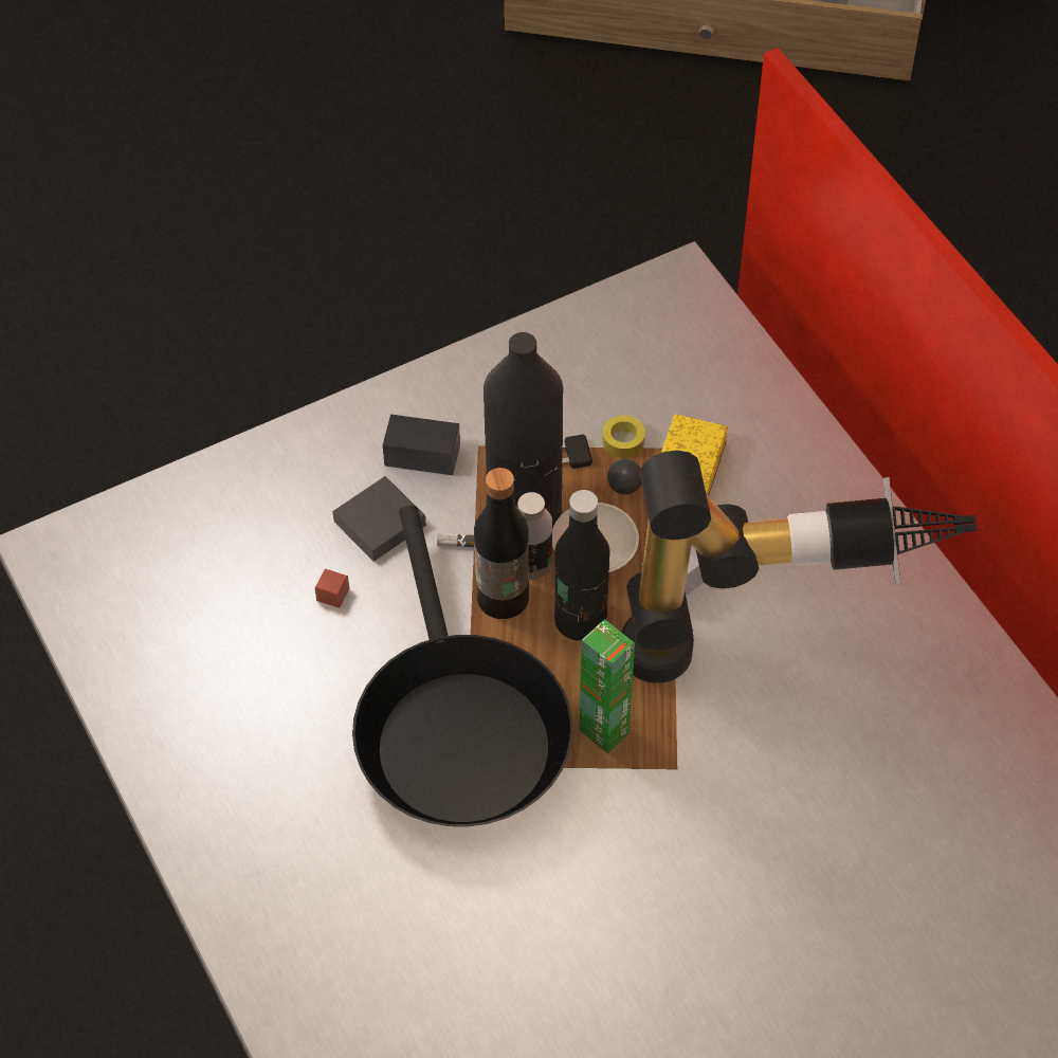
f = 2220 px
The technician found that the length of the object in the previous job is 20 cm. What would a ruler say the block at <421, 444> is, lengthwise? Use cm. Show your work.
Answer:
Distance: about 263.6 cm
Opposite edges: (384, 439), (458, 449)
Size in the image = sqrt((458 - 384)^2 + (449 - 439)^2) = 75 px
Actual size = distance * size in the image / focal length = 263.6 * 75 / 2220 = 8.9 cm
